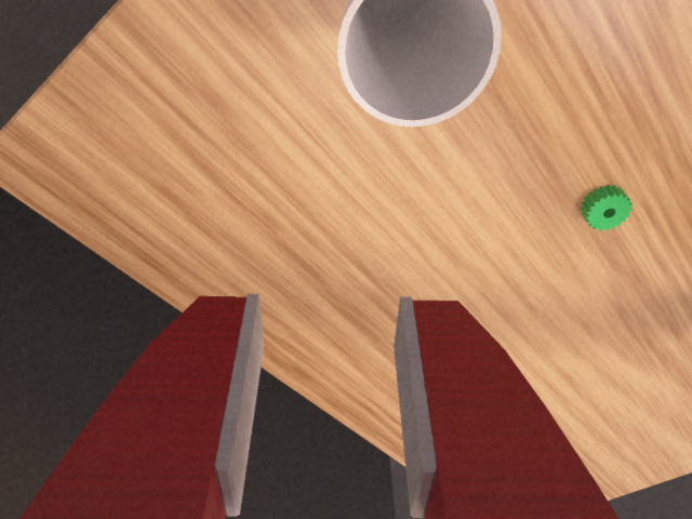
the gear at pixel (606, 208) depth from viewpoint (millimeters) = 391
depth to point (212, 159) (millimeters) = 374
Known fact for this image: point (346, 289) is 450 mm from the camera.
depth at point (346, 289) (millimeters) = 450
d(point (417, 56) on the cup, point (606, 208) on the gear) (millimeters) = 196
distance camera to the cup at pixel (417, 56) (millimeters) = 278
